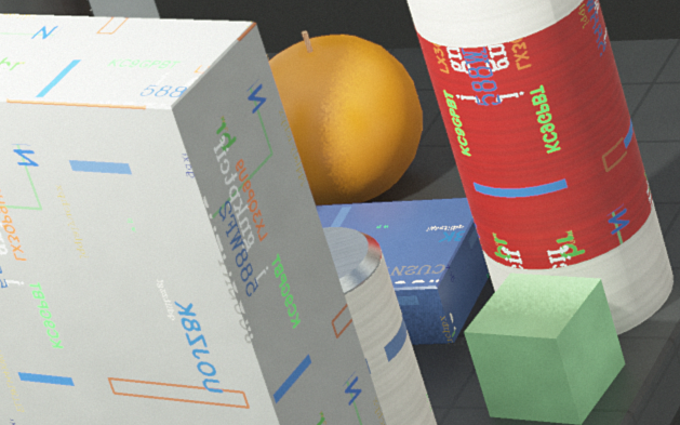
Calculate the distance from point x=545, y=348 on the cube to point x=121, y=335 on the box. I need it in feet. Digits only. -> 0.8
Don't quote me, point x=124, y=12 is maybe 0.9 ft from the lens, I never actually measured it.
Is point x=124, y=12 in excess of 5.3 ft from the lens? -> yes
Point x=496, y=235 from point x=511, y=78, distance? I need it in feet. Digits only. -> 0.3
